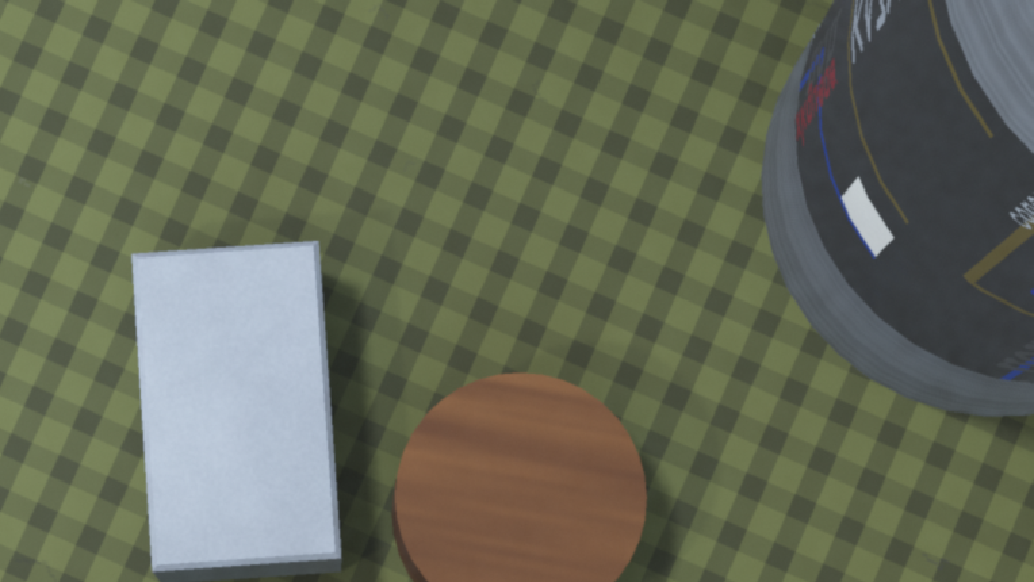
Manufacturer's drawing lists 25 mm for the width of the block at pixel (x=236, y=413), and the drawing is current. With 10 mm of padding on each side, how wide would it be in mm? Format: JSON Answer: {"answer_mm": 45}
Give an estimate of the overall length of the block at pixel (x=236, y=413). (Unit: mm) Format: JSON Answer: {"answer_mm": 44}
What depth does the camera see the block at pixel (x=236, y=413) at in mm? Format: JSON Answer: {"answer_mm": 375}
